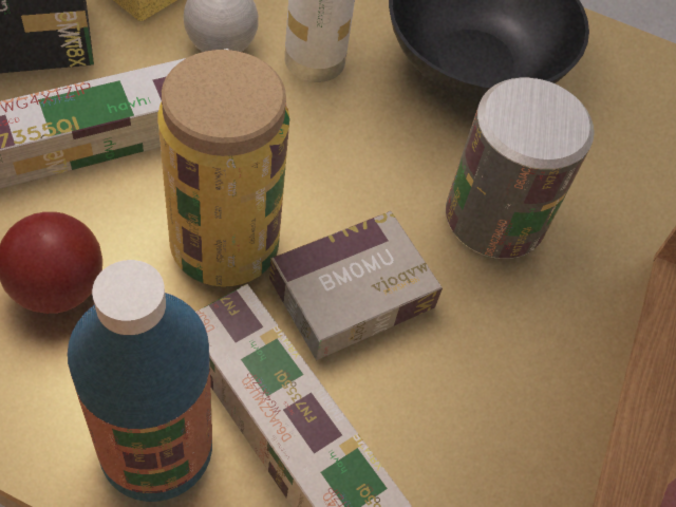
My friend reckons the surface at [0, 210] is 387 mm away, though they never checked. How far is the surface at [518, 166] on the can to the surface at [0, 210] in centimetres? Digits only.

34.4

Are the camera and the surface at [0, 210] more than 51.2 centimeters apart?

Yes

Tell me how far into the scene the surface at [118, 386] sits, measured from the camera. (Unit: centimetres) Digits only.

41.8

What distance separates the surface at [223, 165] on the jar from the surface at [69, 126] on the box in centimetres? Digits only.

17.3

